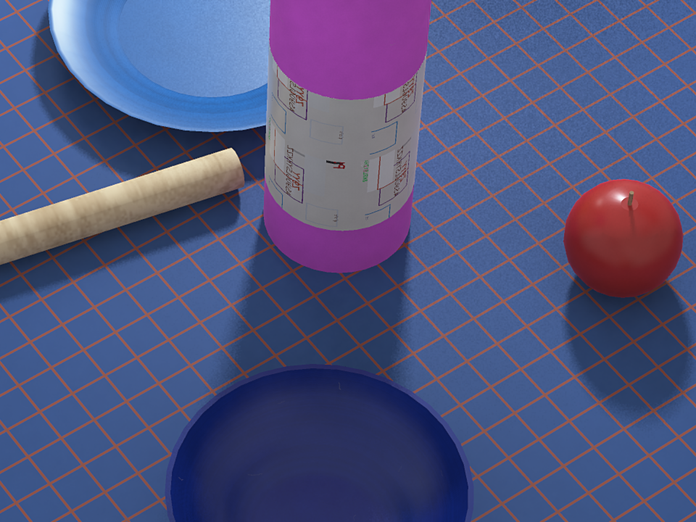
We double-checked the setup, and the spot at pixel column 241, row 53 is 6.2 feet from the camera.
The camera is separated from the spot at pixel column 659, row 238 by 5.7 feet.
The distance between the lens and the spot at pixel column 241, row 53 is 6.2 feet.
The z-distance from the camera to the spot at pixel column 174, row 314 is 5.8 feet.
